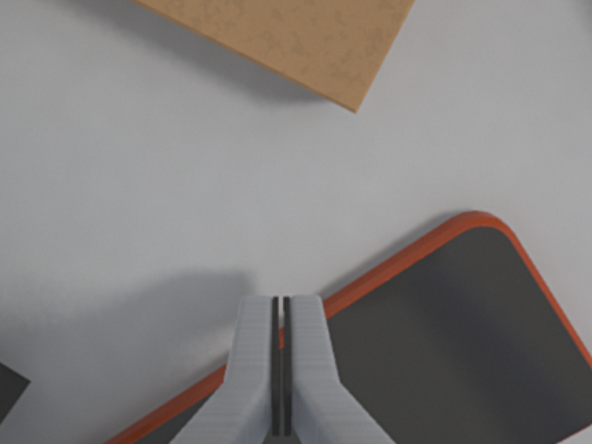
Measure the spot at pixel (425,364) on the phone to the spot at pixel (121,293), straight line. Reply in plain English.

Roughly 84 millimeters.

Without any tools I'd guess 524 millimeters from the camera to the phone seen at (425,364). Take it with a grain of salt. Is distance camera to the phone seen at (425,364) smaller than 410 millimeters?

yes

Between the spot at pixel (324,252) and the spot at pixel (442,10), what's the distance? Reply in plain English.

It's about 65 millimeters.

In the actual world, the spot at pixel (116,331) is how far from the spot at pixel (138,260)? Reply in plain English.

Approximately 23 millimeters.

